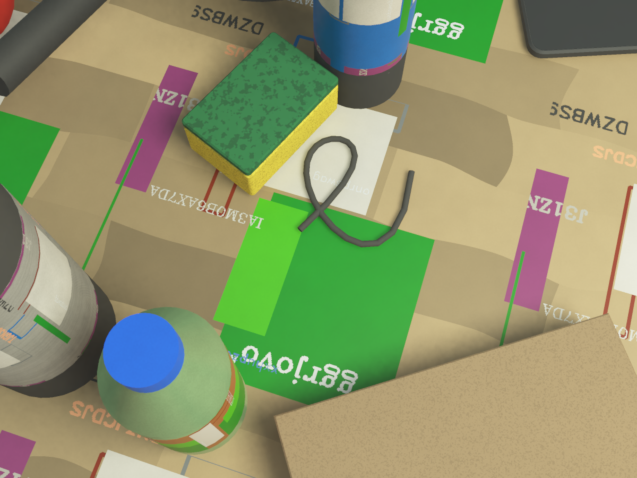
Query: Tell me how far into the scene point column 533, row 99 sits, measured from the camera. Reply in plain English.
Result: I'd estimate 49.9 centimetres.
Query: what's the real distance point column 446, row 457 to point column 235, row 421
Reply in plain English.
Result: Just about 11.2 centimetres.
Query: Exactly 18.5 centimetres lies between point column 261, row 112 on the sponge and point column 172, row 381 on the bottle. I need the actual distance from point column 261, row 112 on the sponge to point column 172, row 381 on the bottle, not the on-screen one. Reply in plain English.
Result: 18.5 centimetres, going by the figure you gave.
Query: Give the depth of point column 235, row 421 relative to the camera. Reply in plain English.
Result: The depth is 36.7 centimetres.
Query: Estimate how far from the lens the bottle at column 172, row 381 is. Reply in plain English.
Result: It's 27.8 centimetres away.
